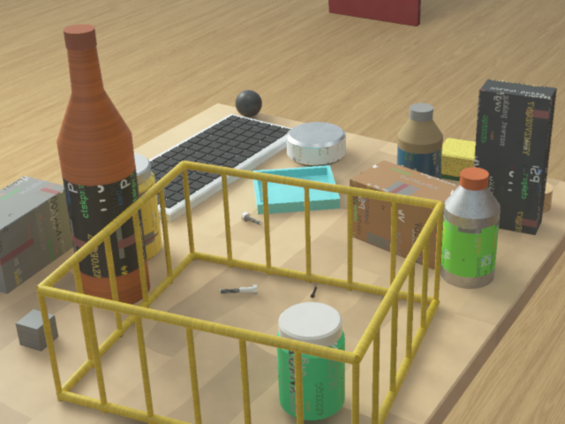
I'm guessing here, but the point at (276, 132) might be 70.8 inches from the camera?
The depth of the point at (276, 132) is 54.4 inches.
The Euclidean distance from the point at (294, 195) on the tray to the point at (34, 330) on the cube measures 16.3 inches.
